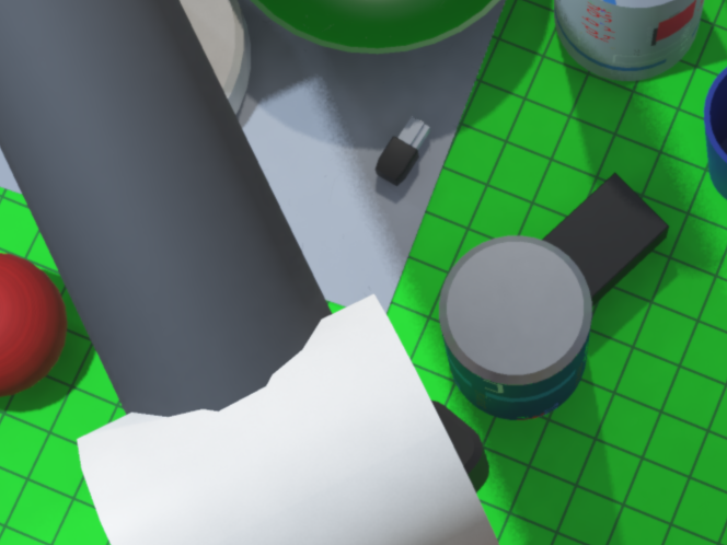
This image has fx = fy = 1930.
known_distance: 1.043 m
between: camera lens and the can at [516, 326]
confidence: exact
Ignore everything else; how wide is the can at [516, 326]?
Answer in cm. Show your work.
Distance from the camera ~ 104.3 cm (as stated)
Edges: (441, 327), (589, 327)
Apparent span = 589 - 441 = 148 px
Actual span = distance from the camera * apparent span / focal length = 104.3 * 148 / 1930 = 8.0 cm
